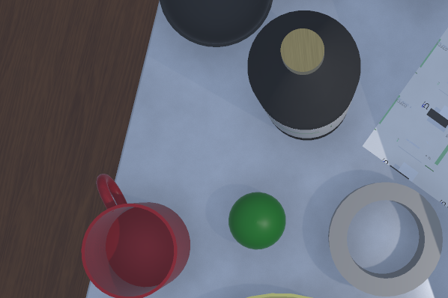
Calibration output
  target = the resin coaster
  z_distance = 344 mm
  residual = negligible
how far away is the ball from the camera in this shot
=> 841 mm.
